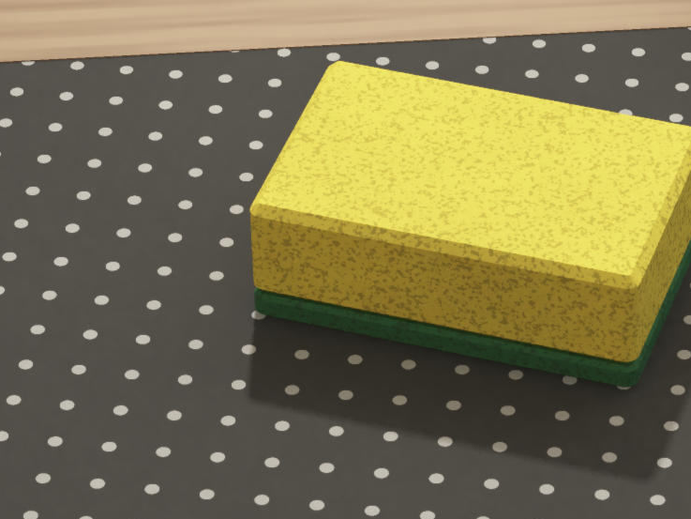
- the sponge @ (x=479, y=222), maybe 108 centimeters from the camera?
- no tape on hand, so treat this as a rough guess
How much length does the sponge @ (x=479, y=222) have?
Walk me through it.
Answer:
Distance ≈ 101.5 cm
Endpoints: (266, 178), (689, 263)
Size in the image = √((689 - 266)² + (263 - 178)²) = 431 px
Focal length ≈ 4770 px
True size = distance × size in the image / focal length = 101.5 × 431 / 4770 = 9.2 cm
